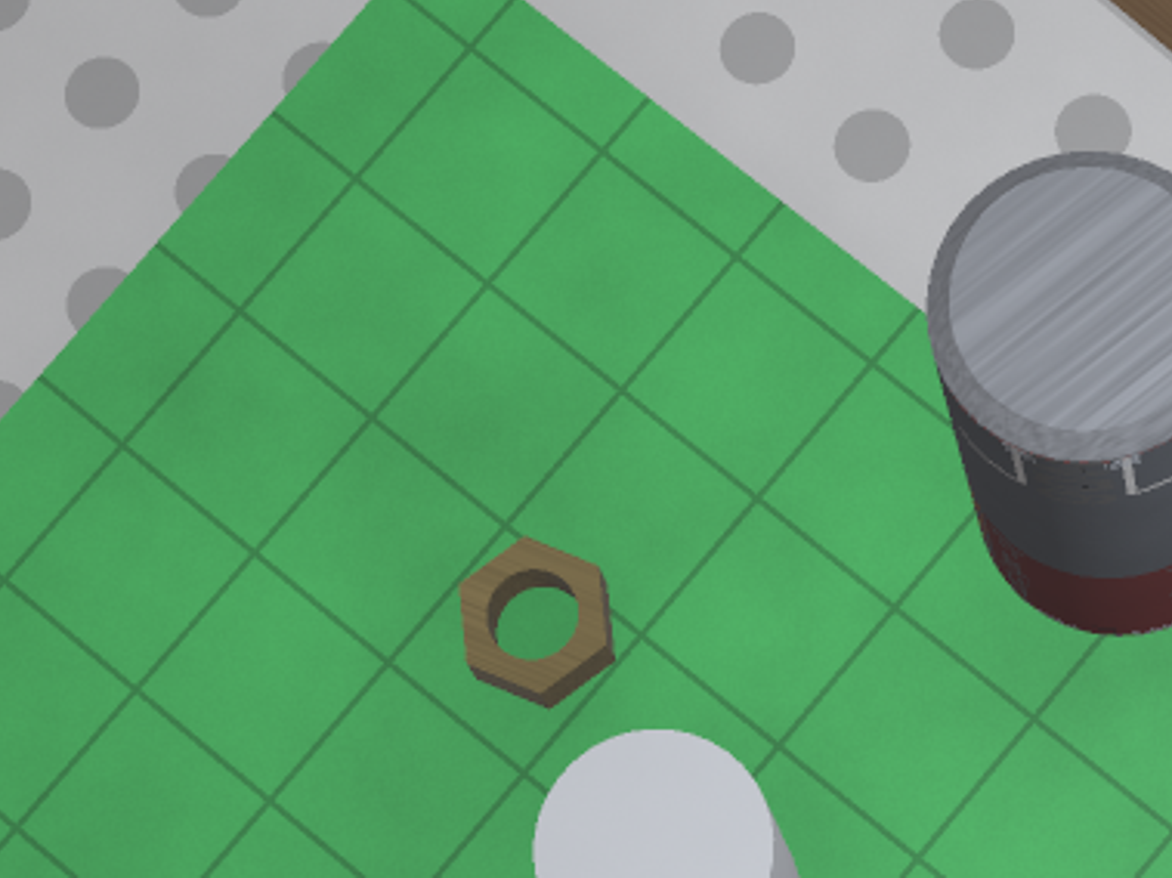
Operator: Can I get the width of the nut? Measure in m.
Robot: approx. 0.029 m
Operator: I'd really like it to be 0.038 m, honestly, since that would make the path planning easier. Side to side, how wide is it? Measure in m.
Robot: approx. 0.029 m
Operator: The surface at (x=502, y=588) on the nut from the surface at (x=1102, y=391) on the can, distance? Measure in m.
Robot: approx. 0.169 m
